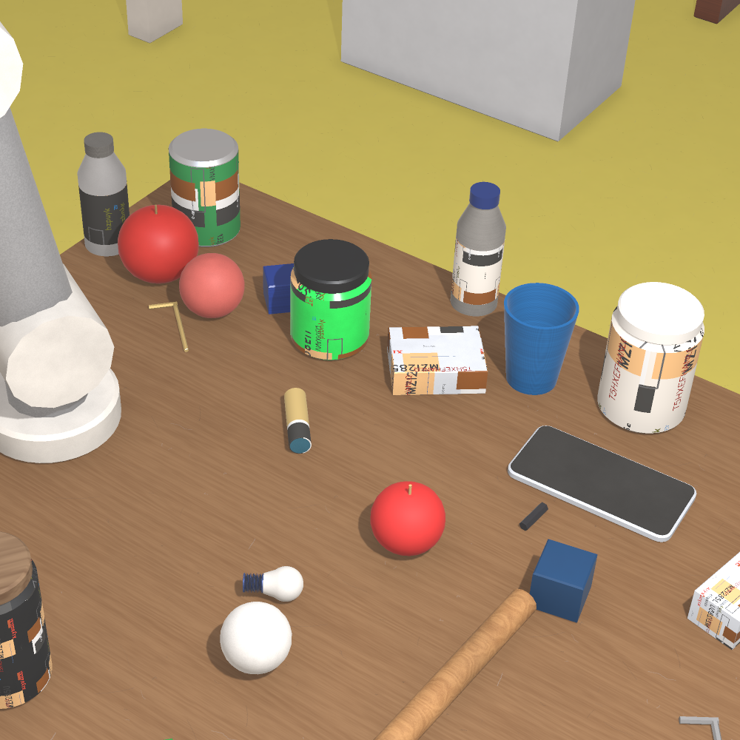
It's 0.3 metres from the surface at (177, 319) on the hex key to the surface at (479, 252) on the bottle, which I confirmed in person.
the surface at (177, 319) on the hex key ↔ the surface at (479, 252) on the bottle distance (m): 0.3
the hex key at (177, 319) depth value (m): 1.5
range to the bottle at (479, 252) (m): 1.4
